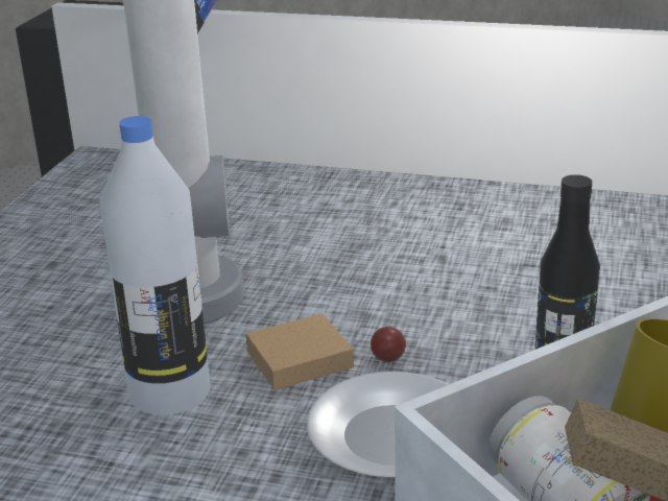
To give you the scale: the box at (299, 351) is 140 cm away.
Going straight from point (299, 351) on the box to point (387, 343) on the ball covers 12 cm.
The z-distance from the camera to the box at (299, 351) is 140 cm.
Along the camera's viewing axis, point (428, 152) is 192 cm out.
